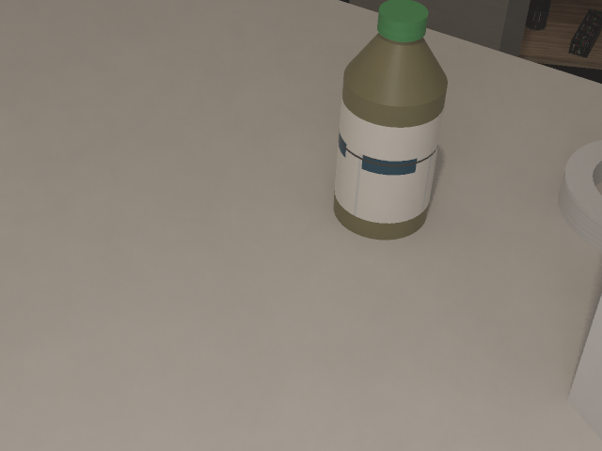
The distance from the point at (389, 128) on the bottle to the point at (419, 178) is 2 in.
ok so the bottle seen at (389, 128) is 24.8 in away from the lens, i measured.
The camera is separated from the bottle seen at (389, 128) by 24.8 in.
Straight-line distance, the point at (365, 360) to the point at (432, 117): 6.2 in.
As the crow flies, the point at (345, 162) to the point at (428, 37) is 11 in.
